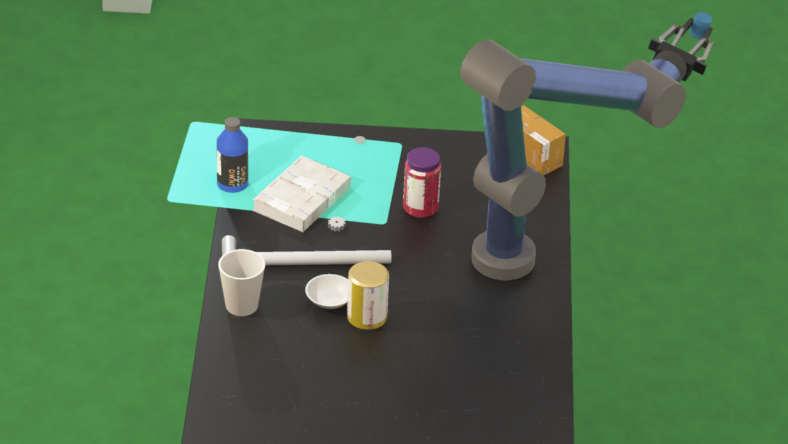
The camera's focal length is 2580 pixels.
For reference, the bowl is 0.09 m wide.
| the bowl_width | 0.09 m |
